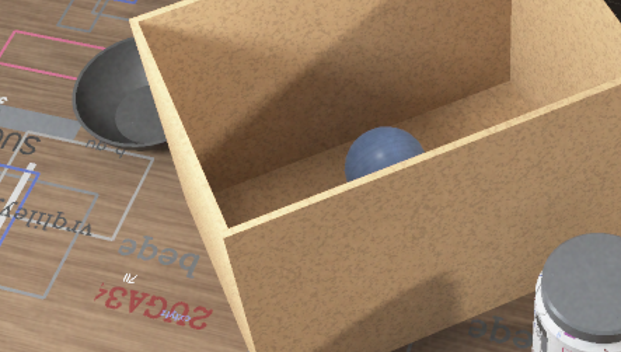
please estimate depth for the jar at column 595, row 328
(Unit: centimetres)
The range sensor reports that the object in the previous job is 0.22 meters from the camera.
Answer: Approx. 83.9 cm.
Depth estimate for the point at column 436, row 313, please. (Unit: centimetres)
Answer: Approx. 98.1 cm.
